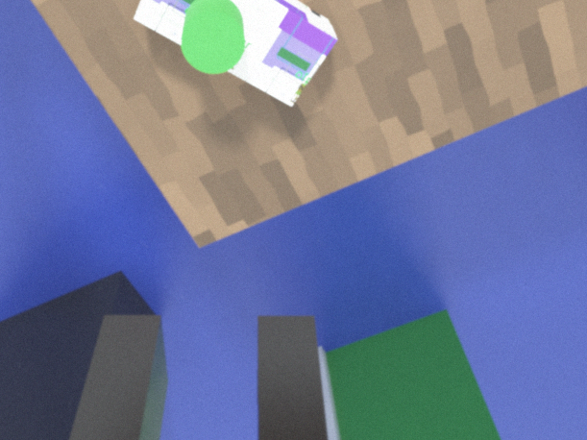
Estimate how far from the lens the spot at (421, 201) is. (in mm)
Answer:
Somewhere near 1686 mm.
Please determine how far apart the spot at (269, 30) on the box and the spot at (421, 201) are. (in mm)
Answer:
Estimated: 1290 mm.
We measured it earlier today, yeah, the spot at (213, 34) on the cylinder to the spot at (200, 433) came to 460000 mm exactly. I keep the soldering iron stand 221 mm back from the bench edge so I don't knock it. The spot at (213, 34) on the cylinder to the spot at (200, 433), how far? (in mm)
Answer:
460000 mm can't be right. It looks like about 1963 mm.
